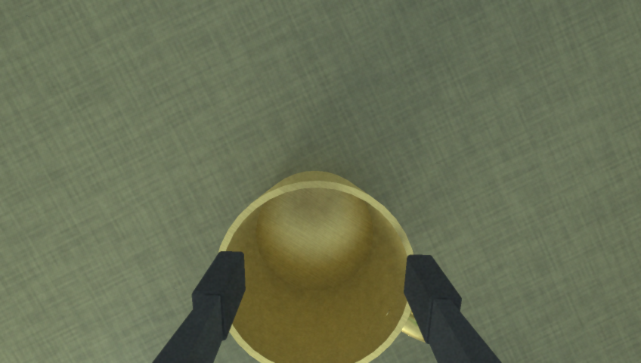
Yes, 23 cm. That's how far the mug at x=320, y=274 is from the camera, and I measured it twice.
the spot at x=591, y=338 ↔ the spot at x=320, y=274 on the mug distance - 21 cm
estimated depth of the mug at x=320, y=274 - 23 cm
